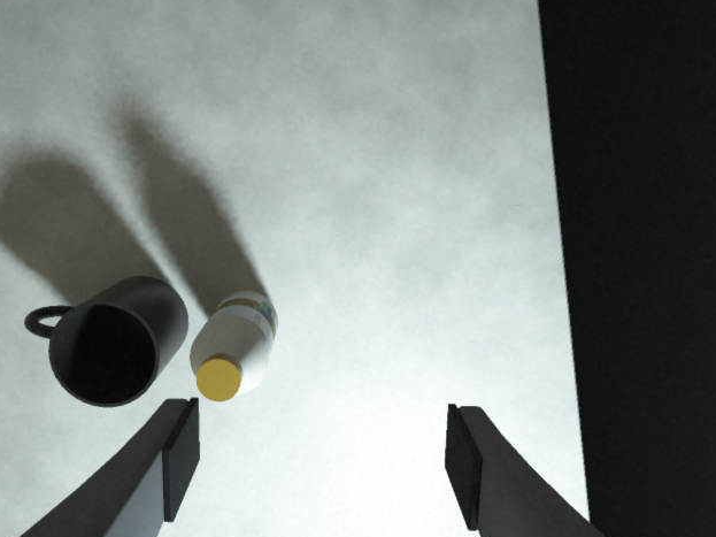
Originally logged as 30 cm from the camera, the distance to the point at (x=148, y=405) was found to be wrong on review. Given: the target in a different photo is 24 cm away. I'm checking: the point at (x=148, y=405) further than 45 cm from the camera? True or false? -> True.
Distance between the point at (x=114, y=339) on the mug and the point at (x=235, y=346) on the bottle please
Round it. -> 18 cm.
